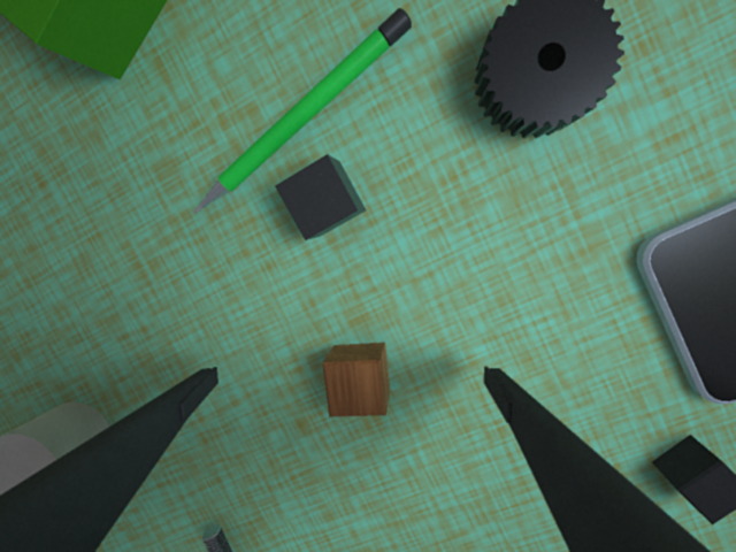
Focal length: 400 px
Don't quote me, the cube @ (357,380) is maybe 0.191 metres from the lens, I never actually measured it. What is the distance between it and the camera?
Approx. 0.164 metres.
